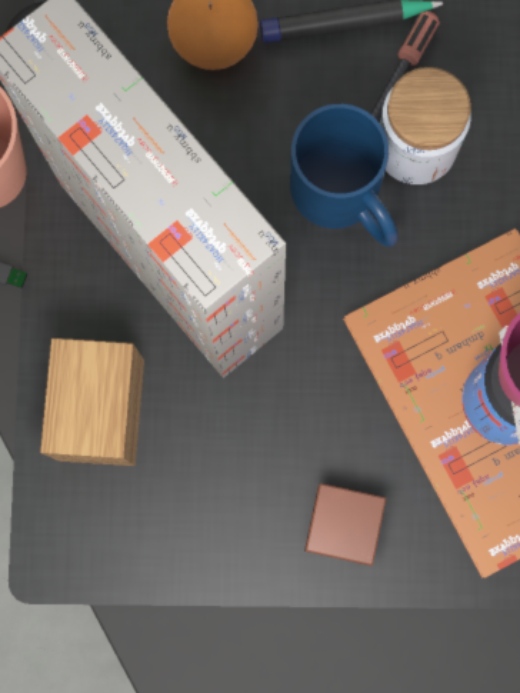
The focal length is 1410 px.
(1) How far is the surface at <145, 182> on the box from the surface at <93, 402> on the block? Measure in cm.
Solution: 23.8 centimetres
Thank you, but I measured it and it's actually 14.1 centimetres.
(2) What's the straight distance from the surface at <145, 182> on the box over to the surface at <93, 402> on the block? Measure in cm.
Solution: 14.1 centimetres
